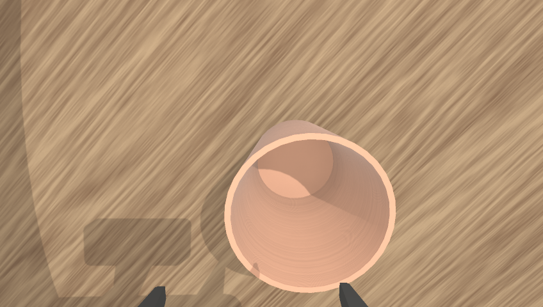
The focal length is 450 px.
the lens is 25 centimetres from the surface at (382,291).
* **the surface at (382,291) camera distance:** 25 centimetres
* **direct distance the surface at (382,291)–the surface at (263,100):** 13 centimetres
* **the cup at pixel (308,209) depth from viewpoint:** 22 centimetres
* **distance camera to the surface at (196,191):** 23 centimetres
